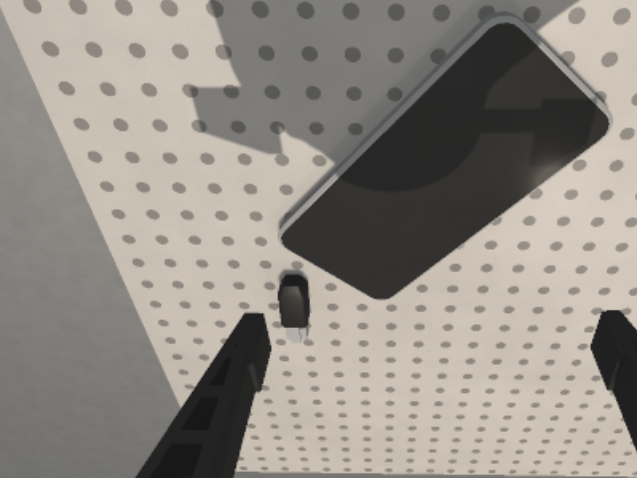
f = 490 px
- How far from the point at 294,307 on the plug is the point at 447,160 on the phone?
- 11.8 centimetres
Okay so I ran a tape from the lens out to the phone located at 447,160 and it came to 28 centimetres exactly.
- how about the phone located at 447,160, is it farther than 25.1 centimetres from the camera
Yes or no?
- yes
